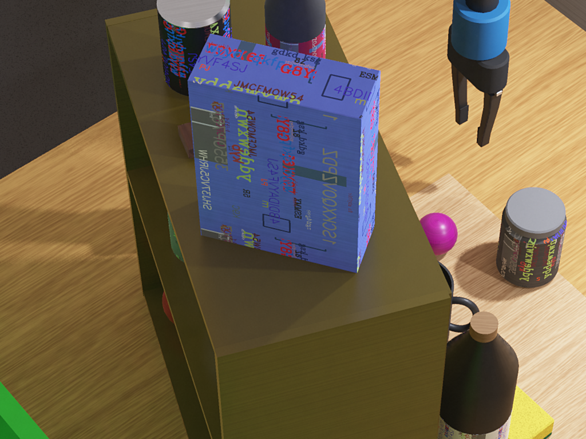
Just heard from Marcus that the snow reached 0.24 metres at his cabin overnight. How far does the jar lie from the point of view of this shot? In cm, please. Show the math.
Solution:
True size ≈ 13.4 cm
Endpoints: (525, 286), (538, 187)
Size in pixels = √((538 − 525)² + (286 − 187)²) = 100 px
Focal length ≈ 1710 px
Depth = focal length × true size / size in pixels = 1710 × 13.4 / 100 = 229.1 cm
